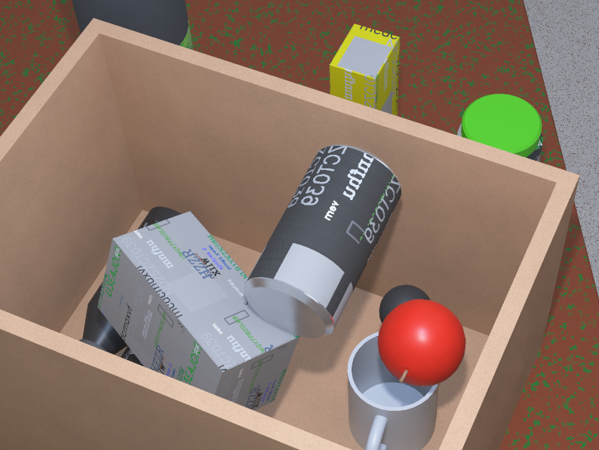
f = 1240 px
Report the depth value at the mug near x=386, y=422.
89.8 cm
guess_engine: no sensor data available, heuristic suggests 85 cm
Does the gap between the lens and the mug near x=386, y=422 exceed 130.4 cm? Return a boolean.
false
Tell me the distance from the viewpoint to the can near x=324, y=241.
80.9 cm
